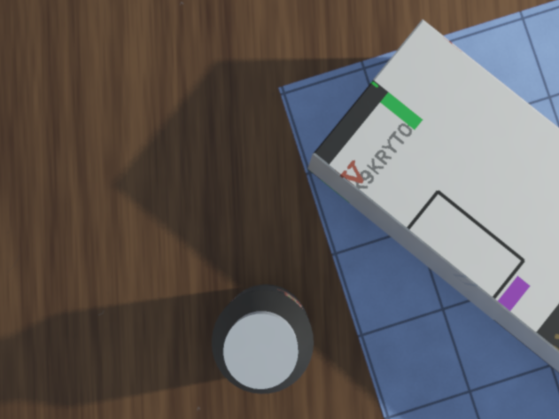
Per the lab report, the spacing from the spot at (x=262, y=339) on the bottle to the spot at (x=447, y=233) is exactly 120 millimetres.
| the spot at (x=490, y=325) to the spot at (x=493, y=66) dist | 173 millimetres |
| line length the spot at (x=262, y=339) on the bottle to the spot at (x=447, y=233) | 120 millimetres |
